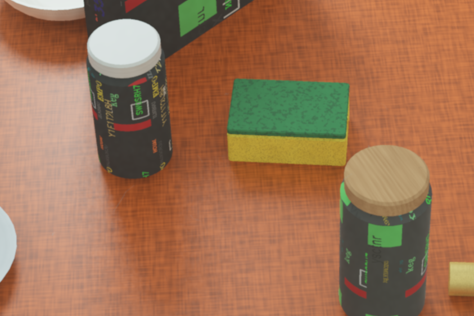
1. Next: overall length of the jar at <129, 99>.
About 0.5 feet
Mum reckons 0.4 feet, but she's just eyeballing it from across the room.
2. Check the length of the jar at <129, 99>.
About 0.5 feet
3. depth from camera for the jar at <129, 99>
About 4.5 feet
